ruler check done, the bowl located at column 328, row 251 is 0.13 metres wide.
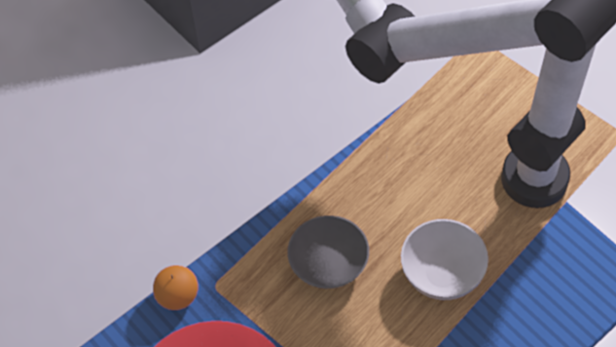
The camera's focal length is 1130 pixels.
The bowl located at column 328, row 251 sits 1.91 metres from the camera.
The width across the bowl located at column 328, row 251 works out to 0.13 metres.
